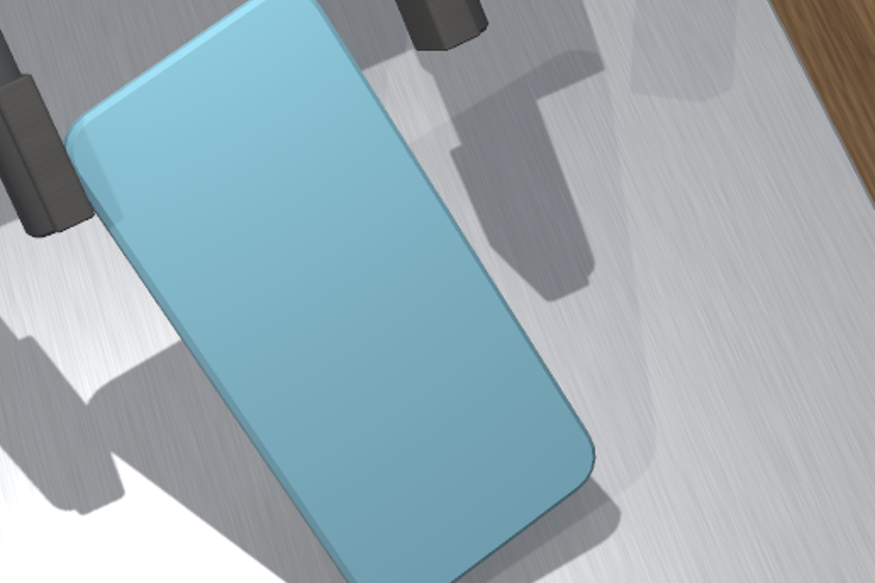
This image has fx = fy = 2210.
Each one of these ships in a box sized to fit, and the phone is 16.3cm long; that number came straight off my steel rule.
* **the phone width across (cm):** 7.9
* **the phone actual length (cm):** 16.3
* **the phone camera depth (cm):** 58.8
